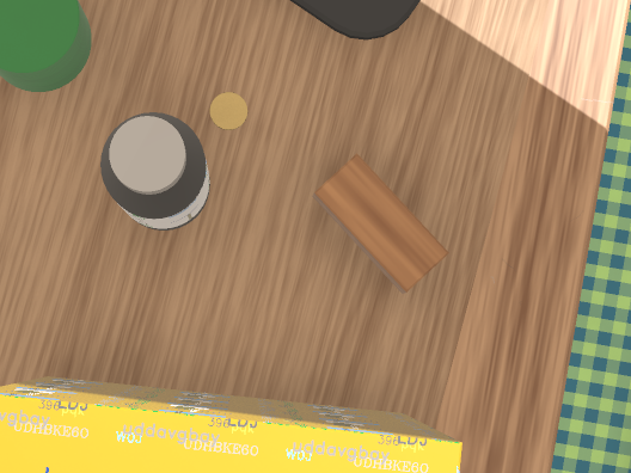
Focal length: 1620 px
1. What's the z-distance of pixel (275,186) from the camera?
About 76.9 cm.
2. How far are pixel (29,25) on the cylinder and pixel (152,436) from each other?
About 23.7 cm.
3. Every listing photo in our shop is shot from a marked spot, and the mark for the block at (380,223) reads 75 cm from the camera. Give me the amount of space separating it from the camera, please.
75 cm.
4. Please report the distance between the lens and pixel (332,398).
About 76.6 cm.
